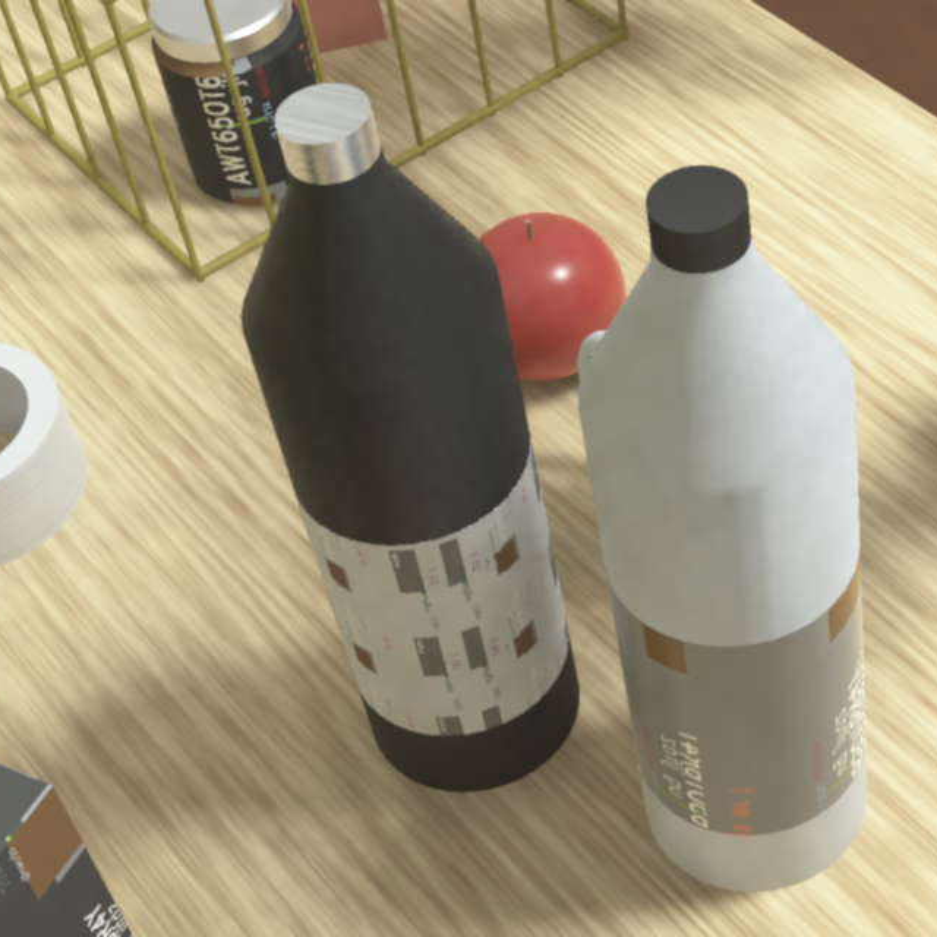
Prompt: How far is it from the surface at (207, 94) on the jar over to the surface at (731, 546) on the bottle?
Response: 0.51 meters.

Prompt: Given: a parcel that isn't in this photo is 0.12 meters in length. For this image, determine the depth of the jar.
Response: 1.059 meters.

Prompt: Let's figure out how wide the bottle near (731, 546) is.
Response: 0.085 meters.

